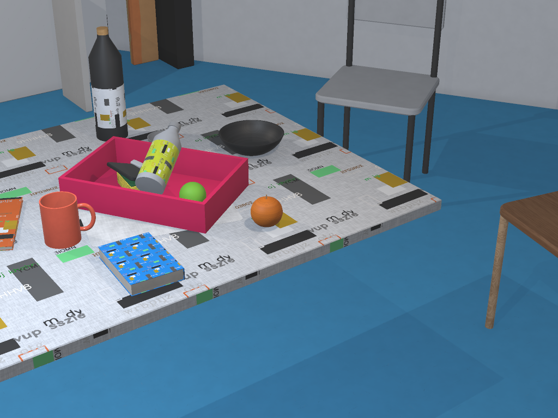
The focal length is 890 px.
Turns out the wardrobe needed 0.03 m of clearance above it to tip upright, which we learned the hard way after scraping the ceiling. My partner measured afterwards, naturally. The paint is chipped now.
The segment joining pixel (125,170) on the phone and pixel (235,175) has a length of 0.27 m.
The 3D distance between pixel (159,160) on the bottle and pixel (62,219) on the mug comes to 0.27 m.
